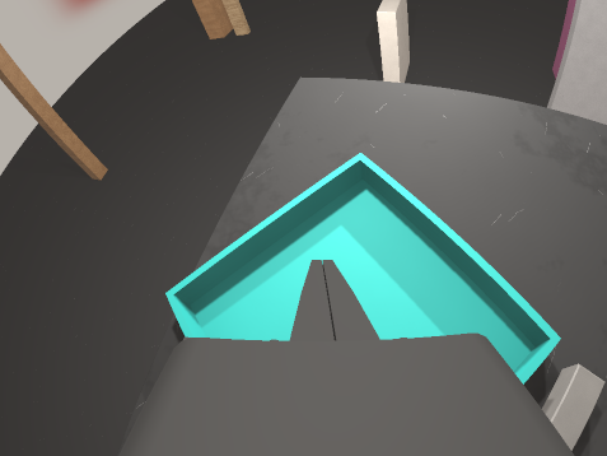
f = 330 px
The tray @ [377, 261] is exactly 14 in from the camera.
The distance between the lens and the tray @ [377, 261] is 14 in.
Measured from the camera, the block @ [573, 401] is 7.8 in away.
